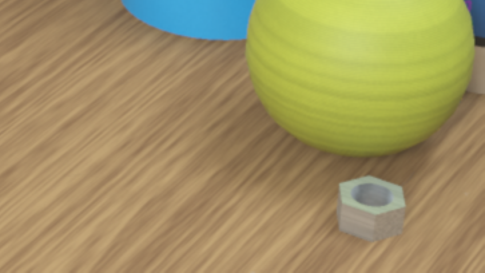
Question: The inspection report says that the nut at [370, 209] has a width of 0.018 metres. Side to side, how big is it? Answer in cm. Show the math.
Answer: Actual span ≈ 1.8 cm (from the question)
No estimate is needed, so the answer is 1.8 cm.
